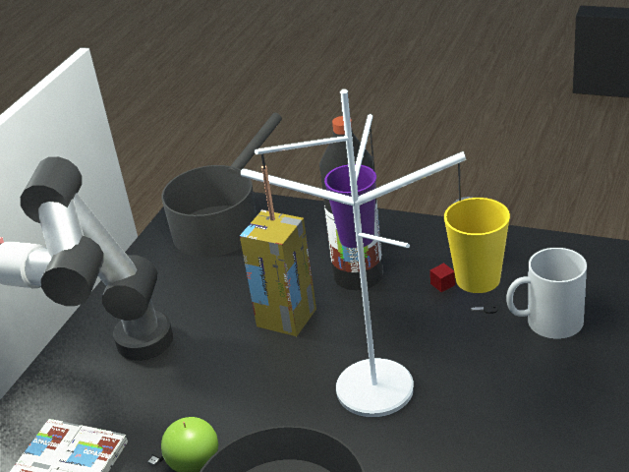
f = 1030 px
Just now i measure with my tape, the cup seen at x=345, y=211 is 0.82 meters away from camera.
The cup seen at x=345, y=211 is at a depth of 0.82 meters.
